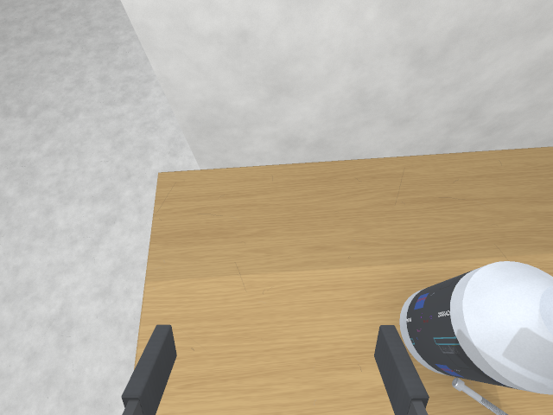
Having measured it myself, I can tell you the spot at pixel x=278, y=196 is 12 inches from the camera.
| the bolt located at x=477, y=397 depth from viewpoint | 8.7 inches |
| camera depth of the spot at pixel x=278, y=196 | 12 inches |
